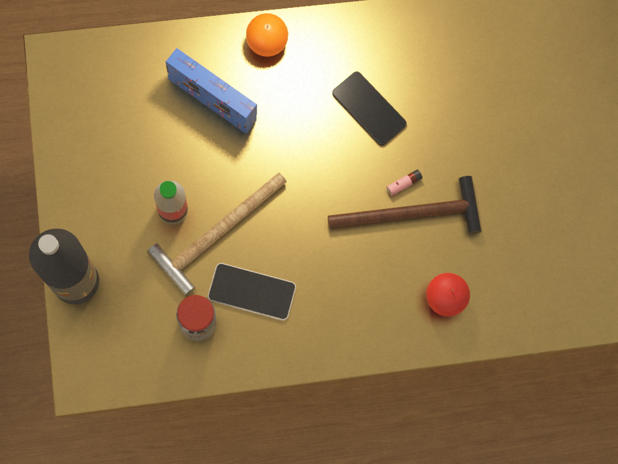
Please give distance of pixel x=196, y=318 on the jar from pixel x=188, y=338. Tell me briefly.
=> My estimate is 0.3 ft.
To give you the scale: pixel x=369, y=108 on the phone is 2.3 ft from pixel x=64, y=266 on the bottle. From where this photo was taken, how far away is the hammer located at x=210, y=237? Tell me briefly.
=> 7 ft from the camera.
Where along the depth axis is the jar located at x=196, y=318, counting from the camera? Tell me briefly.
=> It's 6.6 ft away.
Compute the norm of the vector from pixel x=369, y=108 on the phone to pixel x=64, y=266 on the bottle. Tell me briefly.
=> I get 2.3 ft.
